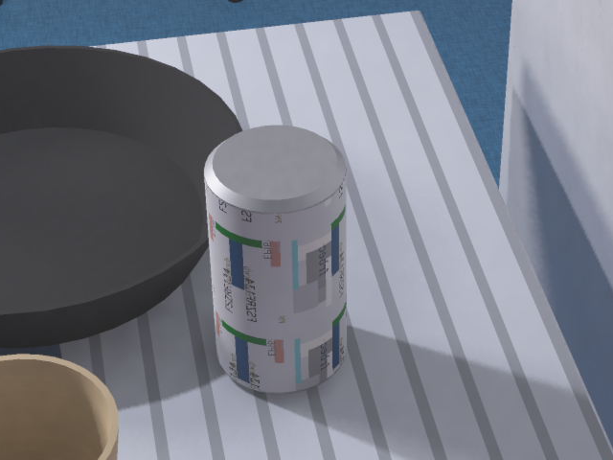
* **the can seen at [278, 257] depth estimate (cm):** 76.1
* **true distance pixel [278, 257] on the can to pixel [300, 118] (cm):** 25.7
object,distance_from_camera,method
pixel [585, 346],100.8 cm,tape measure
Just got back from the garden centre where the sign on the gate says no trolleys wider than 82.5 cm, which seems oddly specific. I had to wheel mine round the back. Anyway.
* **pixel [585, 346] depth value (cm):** 100.8
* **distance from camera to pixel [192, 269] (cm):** 84.8
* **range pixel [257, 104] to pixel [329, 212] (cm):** 25.9
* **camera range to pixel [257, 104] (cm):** 97.6
